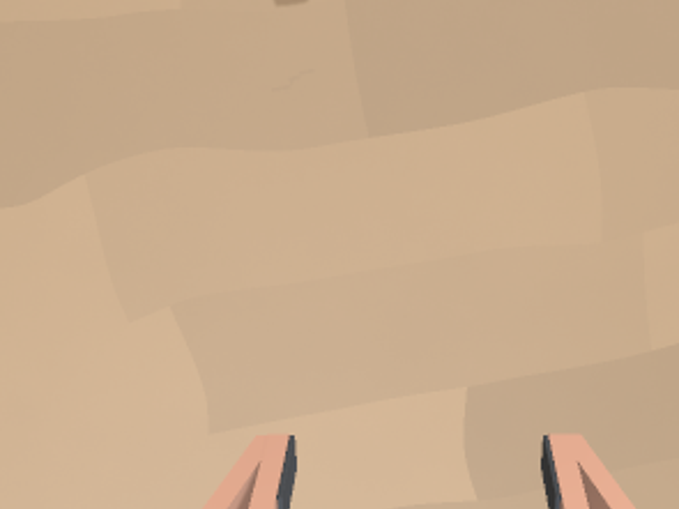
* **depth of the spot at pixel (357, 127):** 192 millimeters
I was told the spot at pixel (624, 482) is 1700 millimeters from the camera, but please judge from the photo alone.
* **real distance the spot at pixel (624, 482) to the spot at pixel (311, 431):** 81 millimeters
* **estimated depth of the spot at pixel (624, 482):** 222 millimeters
